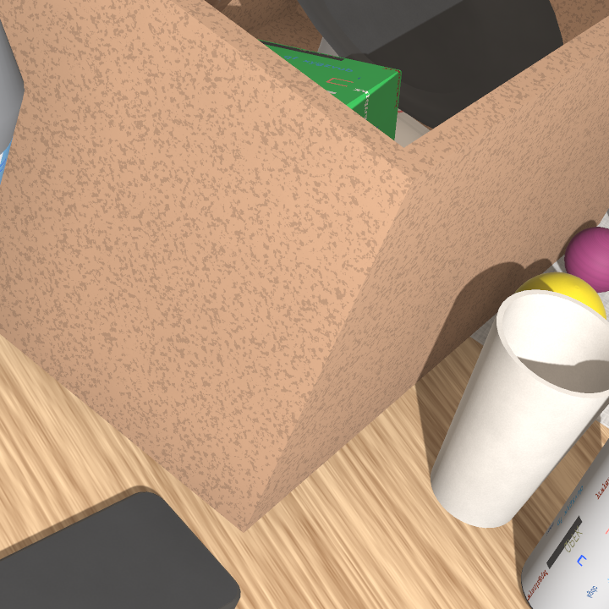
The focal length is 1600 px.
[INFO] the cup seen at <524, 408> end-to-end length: 12.3 cm
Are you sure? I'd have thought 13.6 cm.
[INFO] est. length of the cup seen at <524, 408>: 12.3 cm
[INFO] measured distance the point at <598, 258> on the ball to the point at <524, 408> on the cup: 22.8 cm
